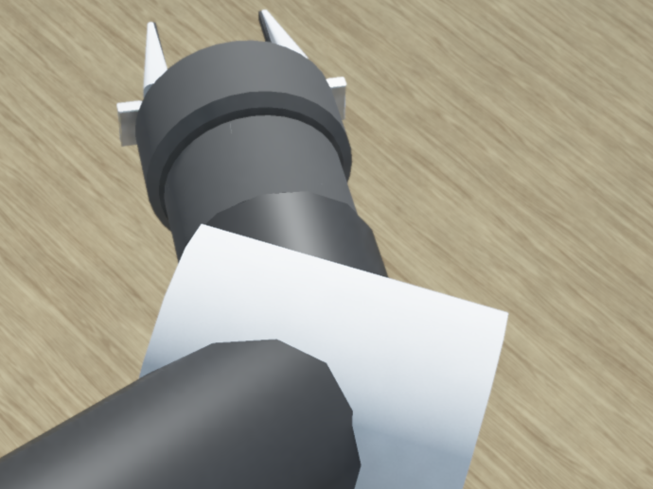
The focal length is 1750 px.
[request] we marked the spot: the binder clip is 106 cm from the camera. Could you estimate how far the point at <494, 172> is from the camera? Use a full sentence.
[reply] The camera is separated from the point at <494, 172> by 238.2 cm.
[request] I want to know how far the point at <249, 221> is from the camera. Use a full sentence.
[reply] The point at <249, 221> has a depth from the camera of 62.3 cm.
